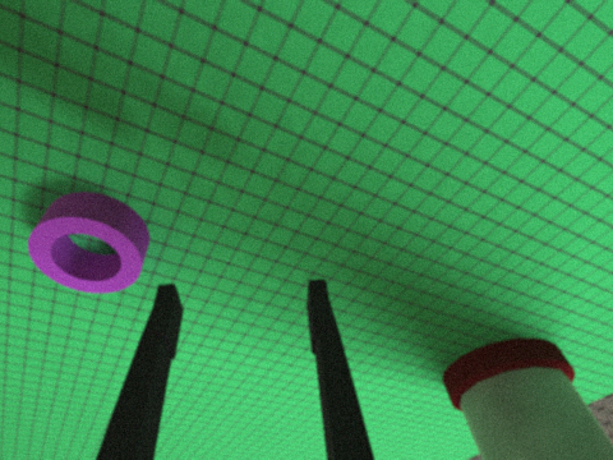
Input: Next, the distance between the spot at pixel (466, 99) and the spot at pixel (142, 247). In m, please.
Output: Taking depth into account, the spot at pixel (466, 99) and the spot at pixel (142, 247) are 0.158 m apart.
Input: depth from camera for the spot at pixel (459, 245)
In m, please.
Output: The spot at pixel (459, 245) is at a depth of 0.217 m.
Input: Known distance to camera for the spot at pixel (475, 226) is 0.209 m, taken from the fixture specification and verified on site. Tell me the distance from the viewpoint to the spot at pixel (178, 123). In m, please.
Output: The camera sees the spot at pixel (178, 123) at a depth of 0.149 m.
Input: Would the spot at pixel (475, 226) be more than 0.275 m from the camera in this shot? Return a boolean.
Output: False
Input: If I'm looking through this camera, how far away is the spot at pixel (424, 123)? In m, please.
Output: The distance between the lens and the spot at pixel (424, 123) is 0.165 m.
